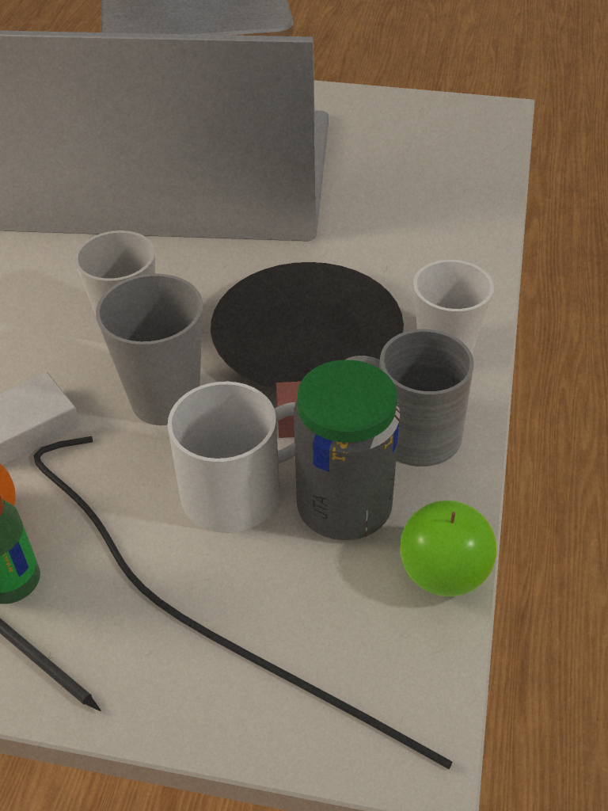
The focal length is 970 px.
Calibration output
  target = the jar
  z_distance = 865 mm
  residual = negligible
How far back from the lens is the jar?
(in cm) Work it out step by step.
Distance ≈ 86.5 cm (given)
No estimate is needed, so the answer is 86.5 cm.
